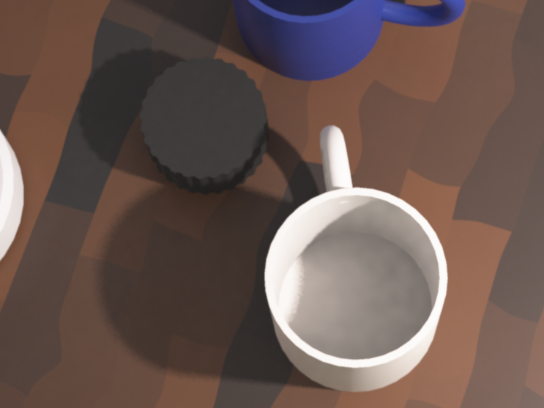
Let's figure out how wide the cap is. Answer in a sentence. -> Width-wise, the cap comes in at 0.06 m.
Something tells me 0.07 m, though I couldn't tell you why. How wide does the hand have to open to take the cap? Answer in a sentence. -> Measured across, the cap comes to 0.06 m.
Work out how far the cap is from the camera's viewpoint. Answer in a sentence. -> Along the camera's viewing axis, the cap is 0.85 m out.
